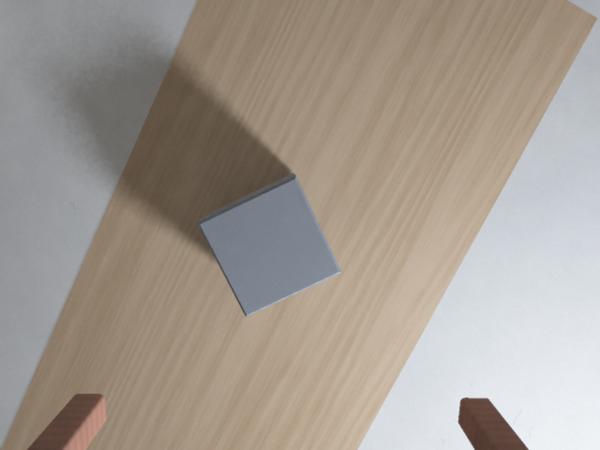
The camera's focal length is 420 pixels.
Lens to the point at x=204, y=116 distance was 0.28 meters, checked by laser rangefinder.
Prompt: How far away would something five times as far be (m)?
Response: 1.4 meters

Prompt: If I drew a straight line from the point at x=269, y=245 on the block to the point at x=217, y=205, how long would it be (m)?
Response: 0.073 meters

